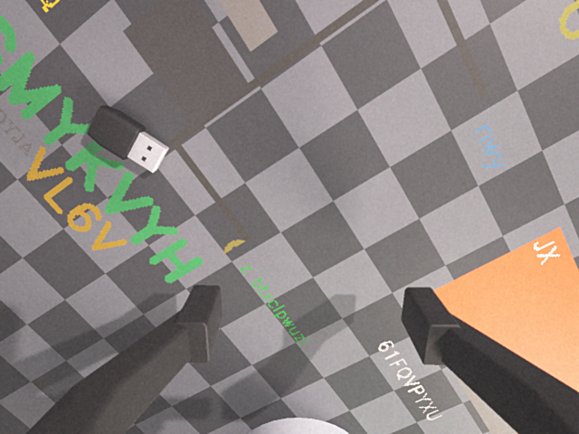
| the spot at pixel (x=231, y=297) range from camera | 17.8 cm |
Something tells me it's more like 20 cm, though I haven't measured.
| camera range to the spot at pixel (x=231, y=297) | 17.8 cm |
